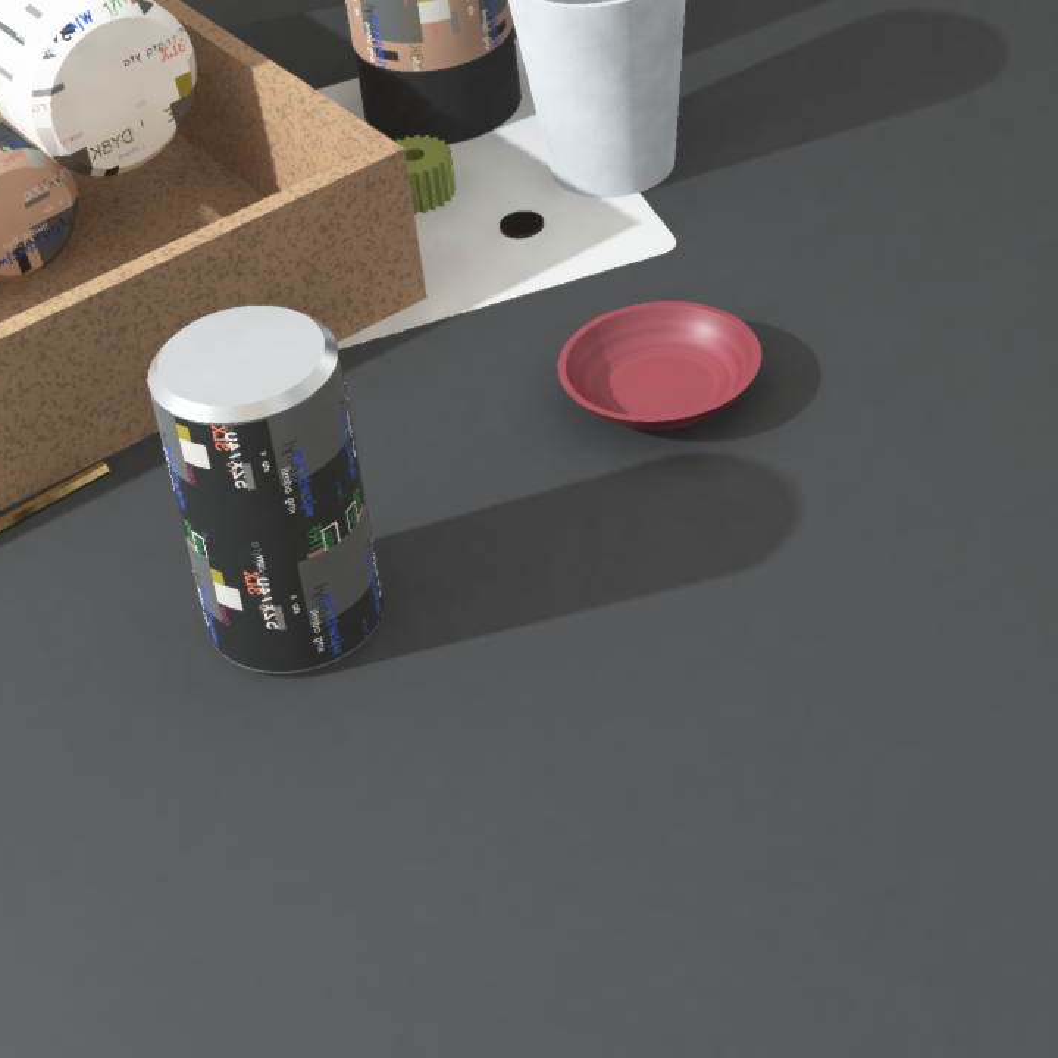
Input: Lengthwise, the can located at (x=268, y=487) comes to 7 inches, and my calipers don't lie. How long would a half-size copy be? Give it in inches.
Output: 3.5 inches
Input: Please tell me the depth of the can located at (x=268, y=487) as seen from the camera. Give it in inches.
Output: 44.6 inches
